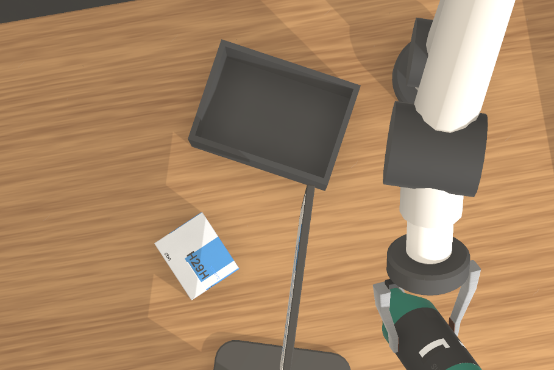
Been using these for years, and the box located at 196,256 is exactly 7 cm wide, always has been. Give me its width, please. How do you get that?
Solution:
Actual size ≈ 7.0 cm (from the question)
There's nothing to calculate: the width is 7.0 cm.
